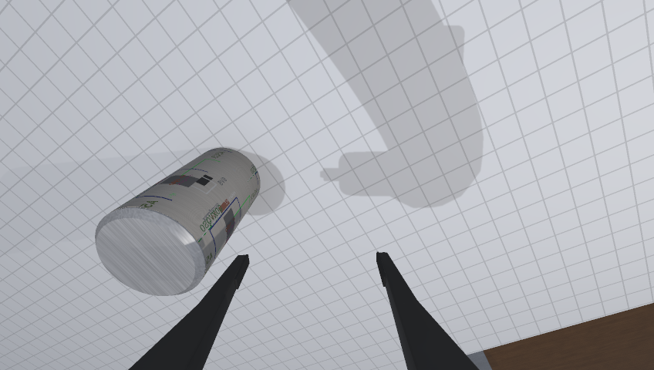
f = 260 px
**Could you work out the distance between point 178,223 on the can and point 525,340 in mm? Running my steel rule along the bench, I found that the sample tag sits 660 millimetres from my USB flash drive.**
2212

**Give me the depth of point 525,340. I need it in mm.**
1634

